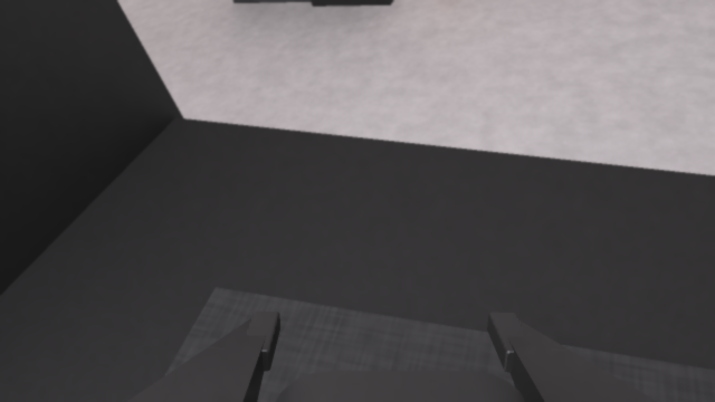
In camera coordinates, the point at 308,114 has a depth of 1912 mm.
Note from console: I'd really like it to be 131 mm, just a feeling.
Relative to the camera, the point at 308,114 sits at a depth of 1912 mm.
